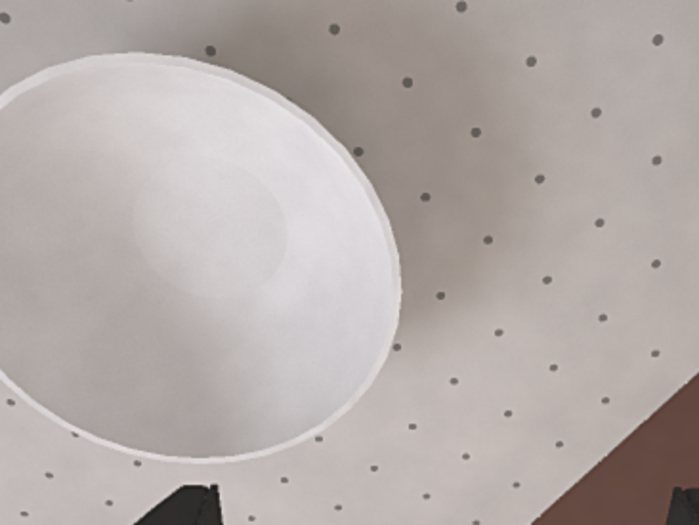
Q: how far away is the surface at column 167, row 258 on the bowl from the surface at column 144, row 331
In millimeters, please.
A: 34 mm
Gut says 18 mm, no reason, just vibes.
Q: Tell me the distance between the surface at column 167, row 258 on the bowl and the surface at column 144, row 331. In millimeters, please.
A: 34 mm
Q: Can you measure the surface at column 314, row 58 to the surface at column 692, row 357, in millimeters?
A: 221 mm
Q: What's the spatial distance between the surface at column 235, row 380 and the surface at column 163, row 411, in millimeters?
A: 32 mm
